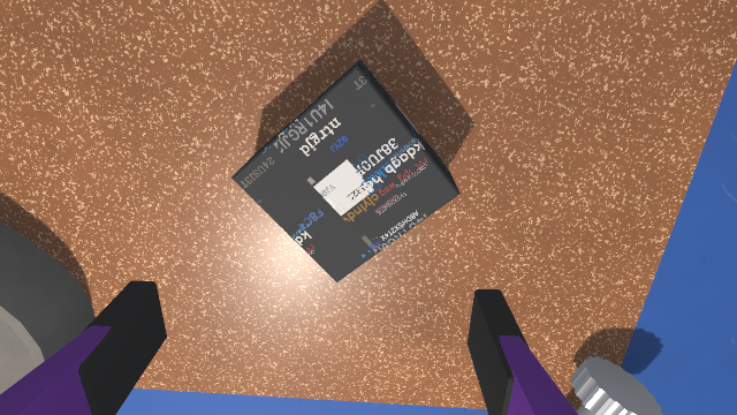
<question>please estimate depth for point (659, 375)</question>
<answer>About 229 millimeters.</answer>
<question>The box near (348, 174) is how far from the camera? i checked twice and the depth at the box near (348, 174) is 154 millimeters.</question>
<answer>154 millimeters.</answer>
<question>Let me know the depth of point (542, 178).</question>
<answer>About 186 millimeters.</answer>
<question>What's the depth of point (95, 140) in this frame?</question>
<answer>About 184 millimeters.</answer>
